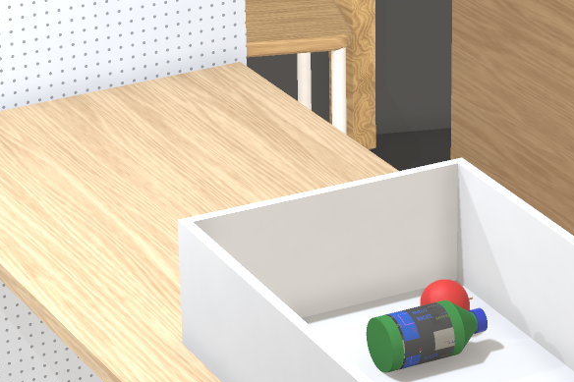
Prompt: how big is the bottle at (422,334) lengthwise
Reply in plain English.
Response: I'd put the bottle at (422,334) at 15 cm.

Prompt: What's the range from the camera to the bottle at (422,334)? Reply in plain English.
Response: Somewhere near 315 cm.

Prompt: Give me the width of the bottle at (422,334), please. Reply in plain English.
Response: My estimate is 7 cm.

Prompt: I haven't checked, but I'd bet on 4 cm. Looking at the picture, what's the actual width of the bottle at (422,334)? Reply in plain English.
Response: Looks like 7 cm.

